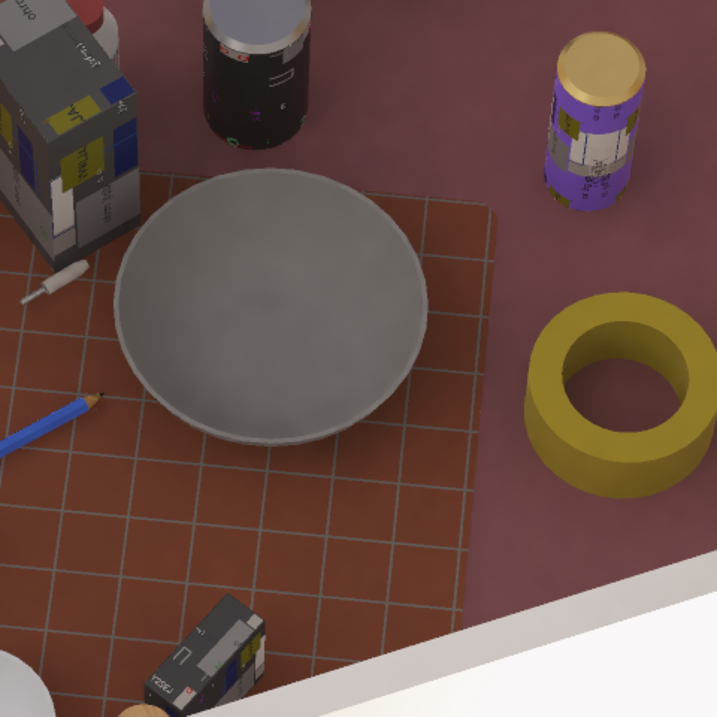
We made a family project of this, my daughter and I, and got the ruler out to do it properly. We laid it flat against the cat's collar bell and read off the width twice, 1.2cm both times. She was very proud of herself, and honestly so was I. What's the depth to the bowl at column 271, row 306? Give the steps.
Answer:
Physical span: about 18.2 cm
Edges: (167, 201), (374, 408)
Span in pixels = sqrt((374 - 167)^2 + (408 - 201)^2) = 293 px
Focal length: about 4580 px
Distance = focal length * physical span / span in pixels = 4580 * 18.2 / 293 = 284.5 cm
